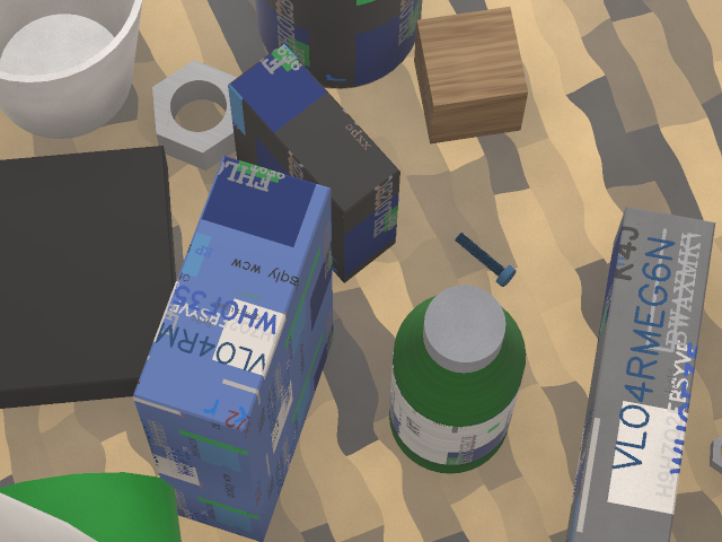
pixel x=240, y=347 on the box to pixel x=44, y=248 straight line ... 0.2 m
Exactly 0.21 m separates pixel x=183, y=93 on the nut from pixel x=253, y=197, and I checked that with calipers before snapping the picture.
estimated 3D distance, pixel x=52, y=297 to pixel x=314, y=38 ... 0.16 m
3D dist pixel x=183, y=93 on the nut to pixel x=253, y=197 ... 0.21 m
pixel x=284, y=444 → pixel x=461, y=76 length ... 0.19 m
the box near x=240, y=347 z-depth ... 0.74 m
